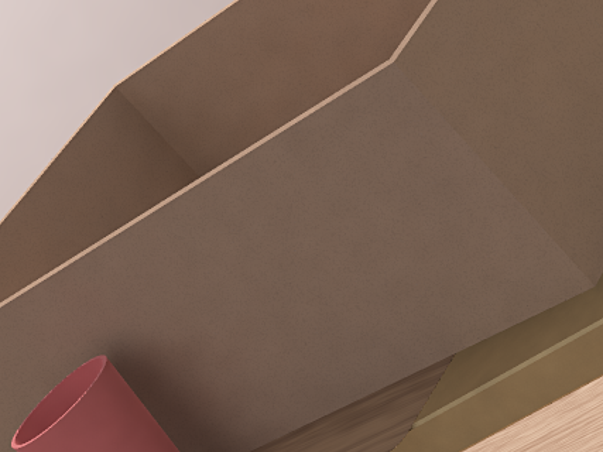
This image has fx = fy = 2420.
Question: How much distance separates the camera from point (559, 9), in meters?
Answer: About 1.41 meters

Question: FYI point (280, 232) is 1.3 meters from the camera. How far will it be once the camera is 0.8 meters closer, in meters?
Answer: 0.5 meters

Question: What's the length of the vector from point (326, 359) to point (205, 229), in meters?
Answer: About 0.1 meters

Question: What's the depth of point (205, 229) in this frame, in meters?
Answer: About 1.32 meters

